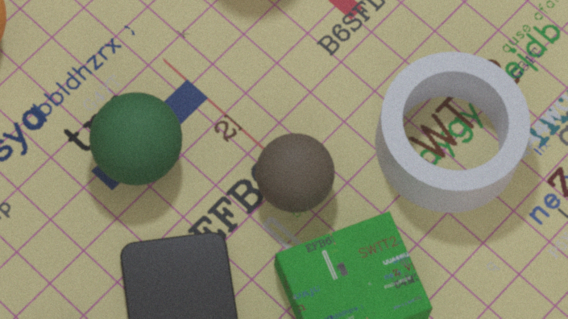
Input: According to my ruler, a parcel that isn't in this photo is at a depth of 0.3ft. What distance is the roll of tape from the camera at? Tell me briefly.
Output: Maybe 4.6ft.
